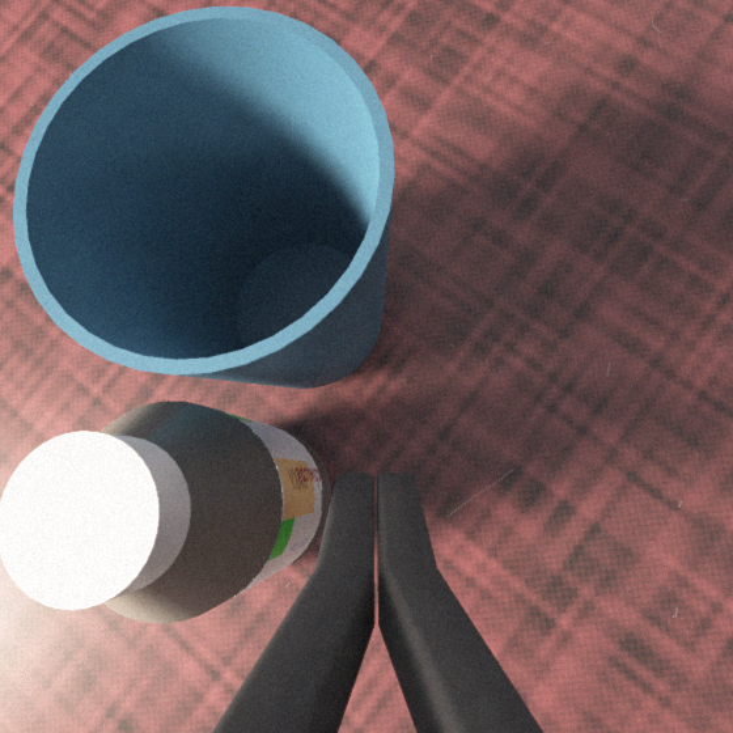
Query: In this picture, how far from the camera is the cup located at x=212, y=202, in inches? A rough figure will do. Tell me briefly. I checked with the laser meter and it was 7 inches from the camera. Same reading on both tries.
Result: 7 inches from the camera.
